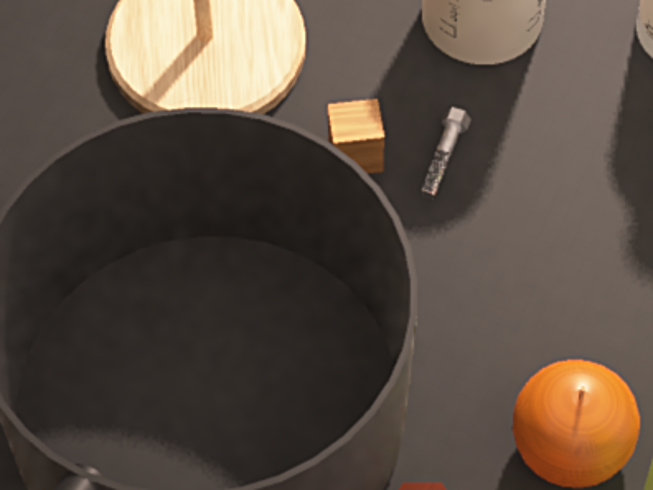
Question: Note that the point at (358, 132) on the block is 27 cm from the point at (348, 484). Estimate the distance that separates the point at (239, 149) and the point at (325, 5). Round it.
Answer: I get 23 cm.

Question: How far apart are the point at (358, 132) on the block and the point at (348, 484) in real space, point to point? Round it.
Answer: It's 27 cm.

